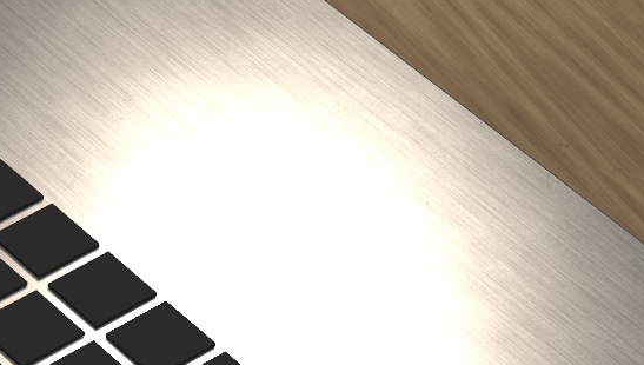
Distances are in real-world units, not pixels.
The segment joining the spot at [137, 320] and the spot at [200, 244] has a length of 28 millimetres.
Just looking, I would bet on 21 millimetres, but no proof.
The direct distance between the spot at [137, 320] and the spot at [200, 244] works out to 28 millimetres.
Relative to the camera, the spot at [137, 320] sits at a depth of 805 millimetres.
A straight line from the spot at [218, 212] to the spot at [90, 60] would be 57 millimetres long.
